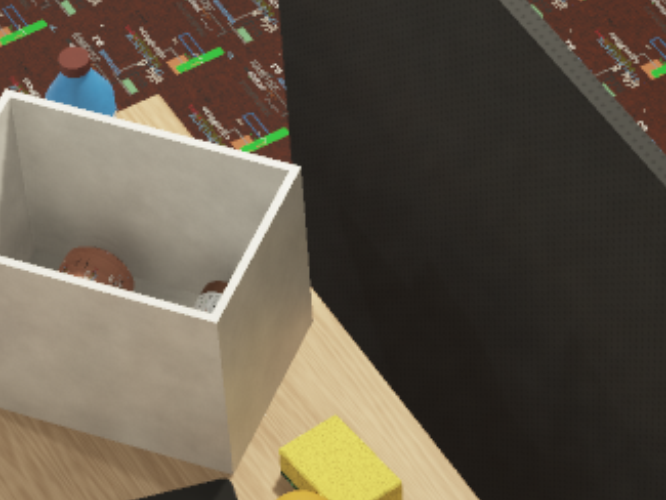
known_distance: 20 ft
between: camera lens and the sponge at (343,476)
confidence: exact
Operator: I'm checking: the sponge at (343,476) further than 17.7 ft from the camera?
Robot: Yes
